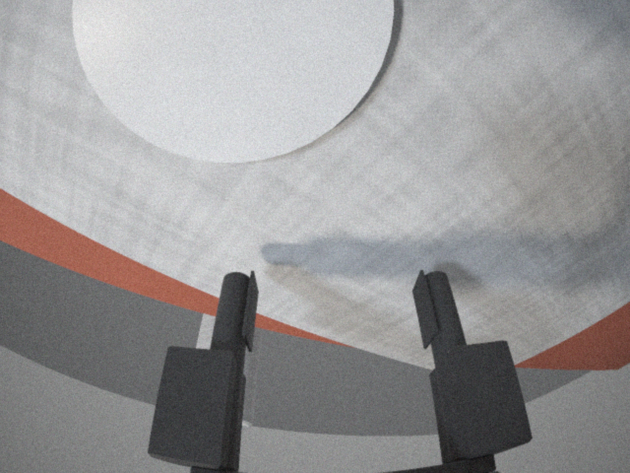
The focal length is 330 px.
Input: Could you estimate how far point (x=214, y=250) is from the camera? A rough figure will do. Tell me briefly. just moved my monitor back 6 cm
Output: Maybe 14 cm.
